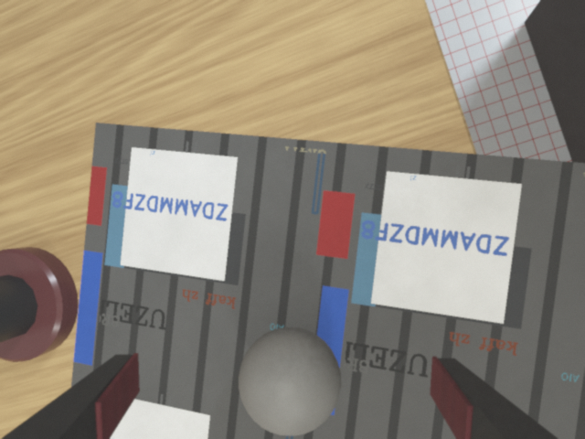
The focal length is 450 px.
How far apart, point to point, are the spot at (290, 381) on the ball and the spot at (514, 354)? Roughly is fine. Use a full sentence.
Measured in 3D, the distance from the spot at (290, 381) on the ball to the spot at (514, 354) is 15cm.

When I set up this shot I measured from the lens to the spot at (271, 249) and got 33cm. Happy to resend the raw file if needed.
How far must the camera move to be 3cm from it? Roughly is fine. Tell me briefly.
Going by the figure you gave, it's 30cm.

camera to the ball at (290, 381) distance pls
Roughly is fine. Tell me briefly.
Measured from the camera, the ball at (290, 381) is 26cm away.

